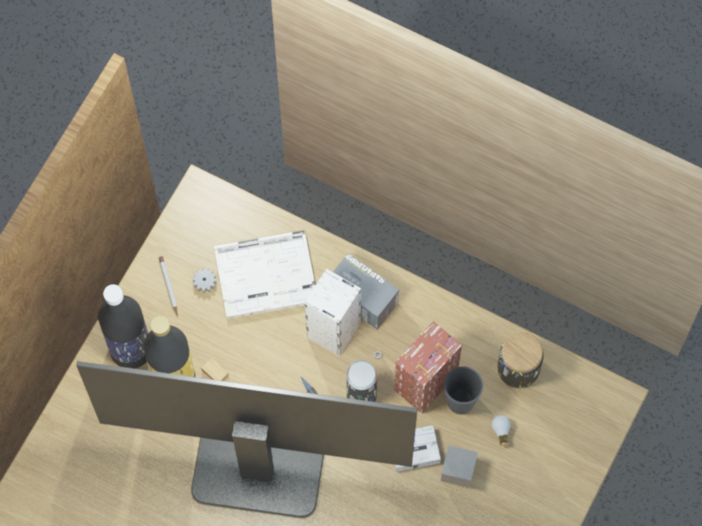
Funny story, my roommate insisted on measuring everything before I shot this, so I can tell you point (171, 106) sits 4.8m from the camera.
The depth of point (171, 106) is 4.8m.
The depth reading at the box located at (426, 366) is 3.66m.
